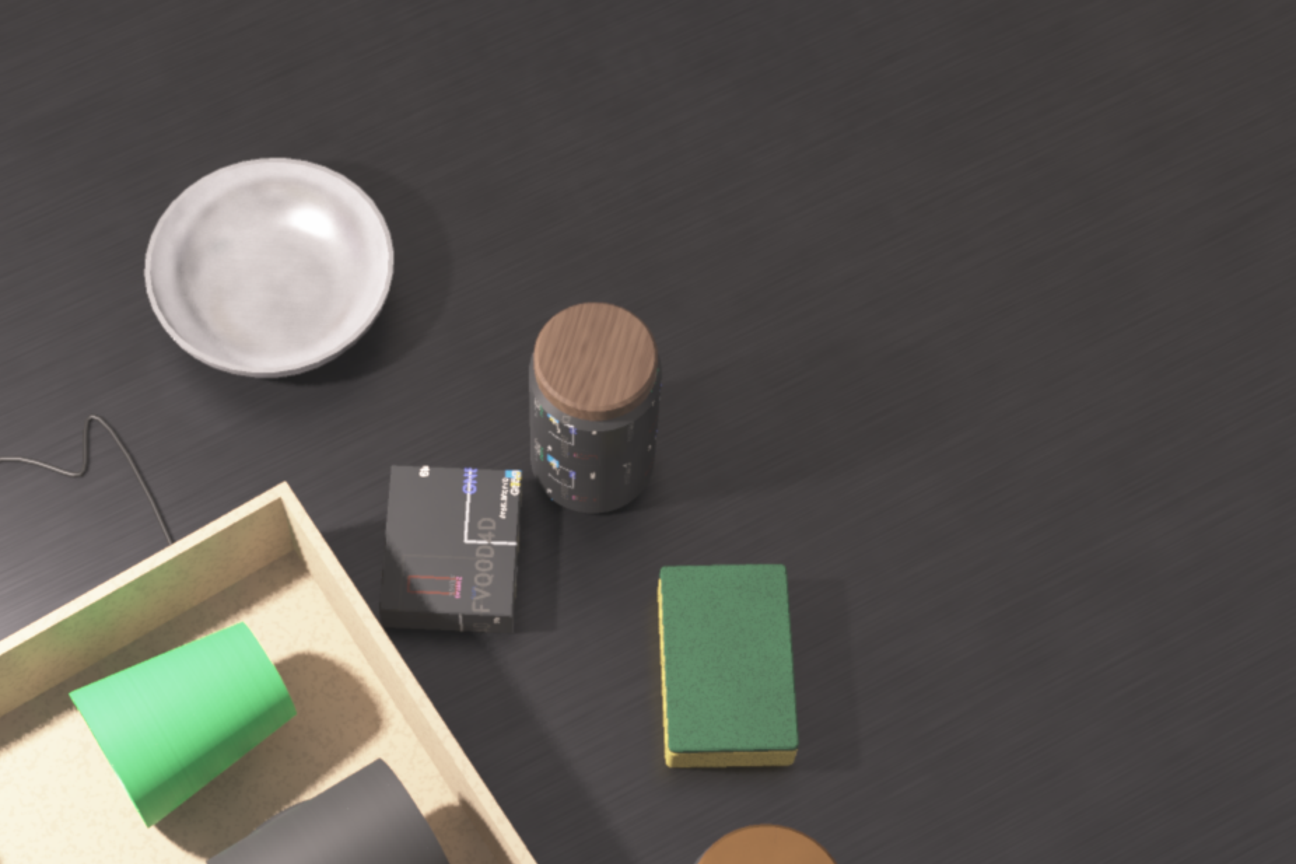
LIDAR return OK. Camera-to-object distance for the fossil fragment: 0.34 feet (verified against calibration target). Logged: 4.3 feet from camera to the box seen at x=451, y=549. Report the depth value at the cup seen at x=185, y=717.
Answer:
about 4 feet
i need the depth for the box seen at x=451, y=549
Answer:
4.3 feet
